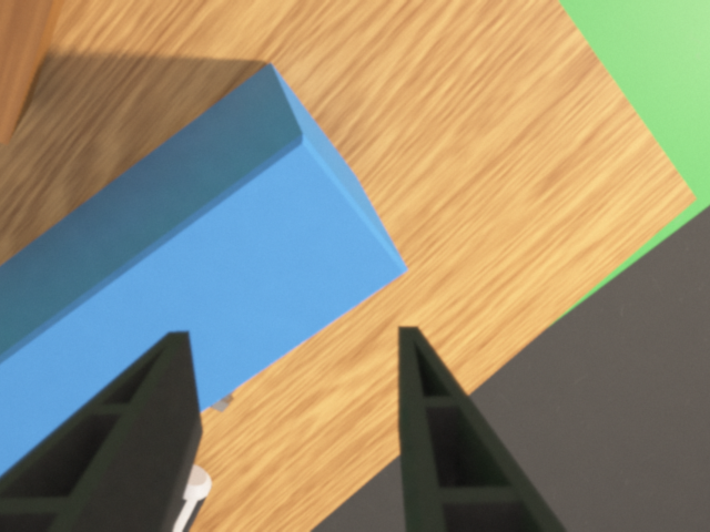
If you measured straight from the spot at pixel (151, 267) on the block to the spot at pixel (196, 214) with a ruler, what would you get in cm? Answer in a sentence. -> A string stretched from the spot at pixel (151, 267) on the block to the spot at pixel (196, 214) would measure 1.7 cm.
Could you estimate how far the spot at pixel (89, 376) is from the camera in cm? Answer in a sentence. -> Seen from the camera, the spot at pixel (89, 376) lies at a depth of 17.2 cm.
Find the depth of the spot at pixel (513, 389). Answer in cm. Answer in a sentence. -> The camera is separated from the spot at pixel (513, 389) by 133.5 cm.
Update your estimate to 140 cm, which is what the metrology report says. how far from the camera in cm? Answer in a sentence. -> The spot at pixel (513, 389) has a depth from the camera of 140 cm.
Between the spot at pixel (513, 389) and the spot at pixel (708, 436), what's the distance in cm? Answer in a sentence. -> Taking depth into account, the spot at pixel (513, 389) and the spot at pixel (708, 436) are 62.8 cm apart.
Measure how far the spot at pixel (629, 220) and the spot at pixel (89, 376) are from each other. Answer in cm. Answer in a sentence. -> From the spot at pixel (629, 220) to the spot at pixel (89, 376) it is 22.1 cm.
